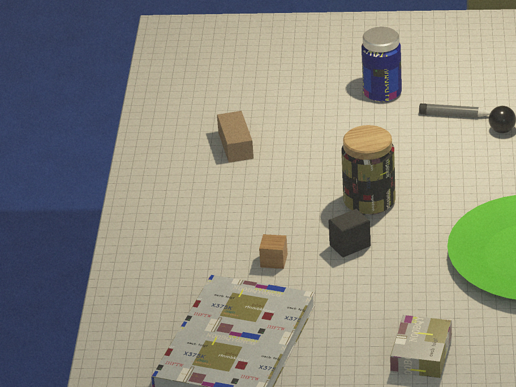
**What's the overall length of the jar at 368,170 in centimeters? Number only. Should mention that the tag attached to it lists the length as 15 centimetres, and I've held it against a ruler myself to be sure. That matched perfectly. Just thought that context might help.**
15

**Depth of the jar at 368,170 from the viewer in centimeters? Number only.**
351

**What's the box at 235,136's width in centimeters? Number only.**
5

